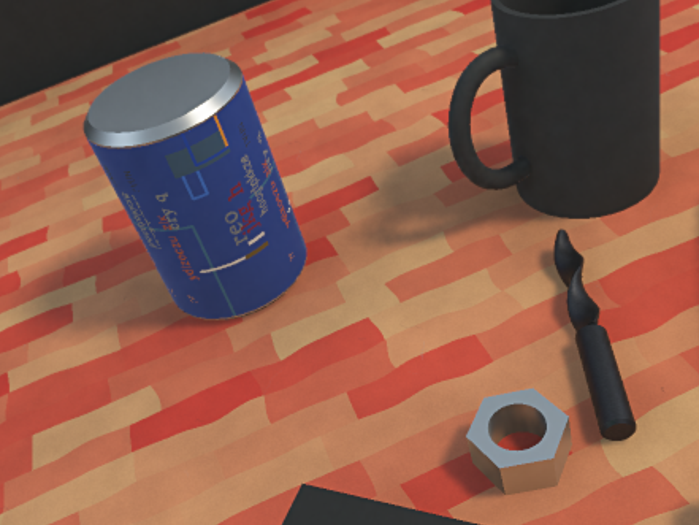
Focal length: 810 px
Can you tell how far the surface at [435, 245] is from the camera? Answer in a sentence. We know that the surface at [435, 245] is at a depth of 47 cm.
The range from the camera to the surface at [435, 245] is 47 cm.
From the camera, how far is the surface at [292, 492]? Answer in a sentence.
The distance between the lens and the surface at [292, 492] is 36.3 cm.
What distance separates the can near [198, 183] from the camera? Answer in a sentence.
The camera depth at the can near [198, 183] is 40.2 cm.
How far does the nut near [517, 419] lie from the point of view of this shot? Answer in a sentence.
The distance between the lens and the nut near [517, 419] is 35.2 cm.
